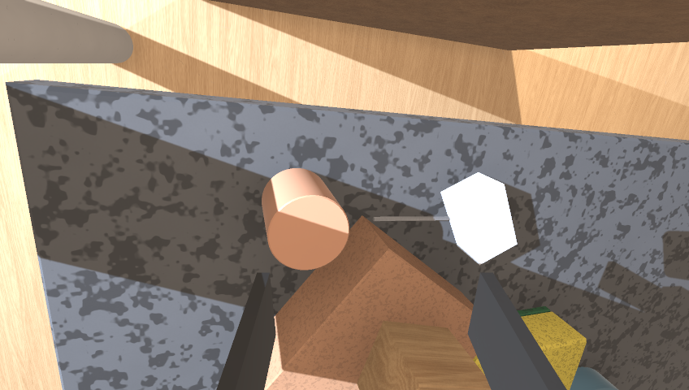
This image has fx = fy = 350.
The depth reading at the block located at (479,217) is 20.7 cm.
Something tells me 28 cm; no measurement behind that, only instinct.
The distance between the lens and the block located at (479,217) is 20.7 cm.
